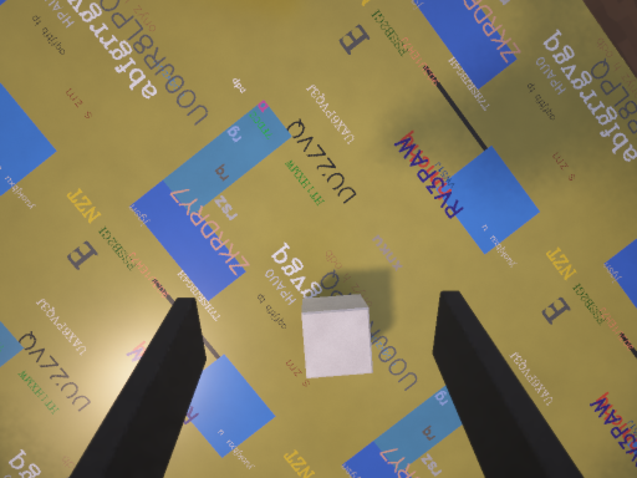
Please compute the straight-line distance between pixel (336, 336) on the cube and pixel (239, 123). It comes to 17.1 cm.
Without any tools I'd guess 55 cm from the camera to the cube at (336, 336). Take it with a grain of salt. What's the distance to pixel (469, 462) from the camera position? Roughly 30.4 cm.
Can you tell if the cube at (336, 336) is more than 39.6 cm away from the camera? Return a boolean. False
